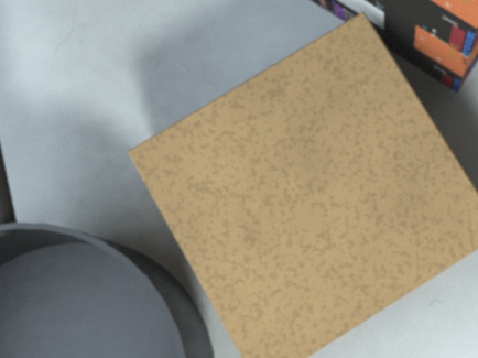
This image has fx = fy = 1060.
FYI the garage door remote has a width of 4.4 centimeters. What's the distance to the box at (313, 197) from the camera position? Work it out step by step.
Actual size ≈ 14.2 cm
Edges: (193, 269), (434, 124)
Size in pixels = √((434 - 193)² + (269 - 124)²) = 281 px
Distance = focal length · actual size / size in pixels = 1060 · 14.2 / 281 = 53.6 cm
